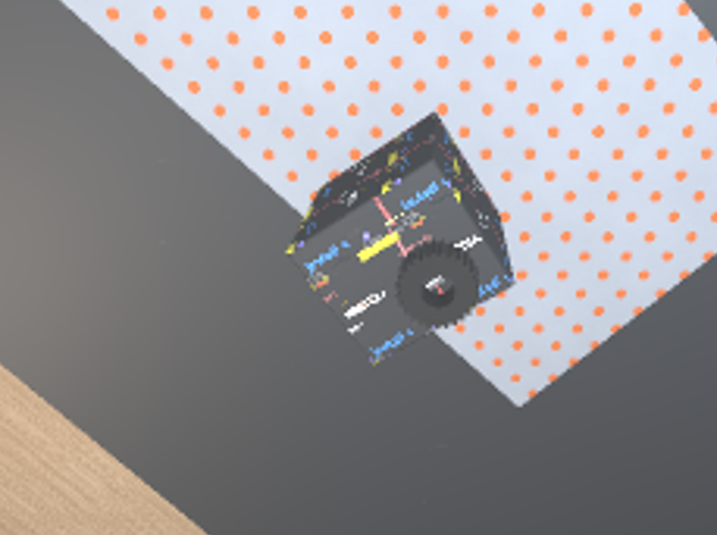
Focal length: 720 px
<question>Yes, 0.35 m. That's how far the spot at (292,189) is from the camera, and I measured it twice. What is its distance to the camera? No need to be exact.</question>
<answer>0.35 m</answer>
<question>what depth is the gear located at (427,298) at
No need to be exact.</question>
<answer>0.26 m</answer>
